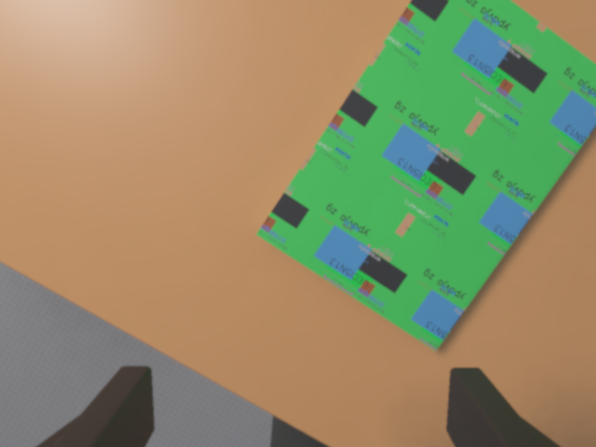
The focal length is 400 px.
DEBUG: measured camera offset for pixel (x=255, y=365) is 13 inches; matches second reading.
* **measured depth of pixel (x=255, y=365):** 13 inches
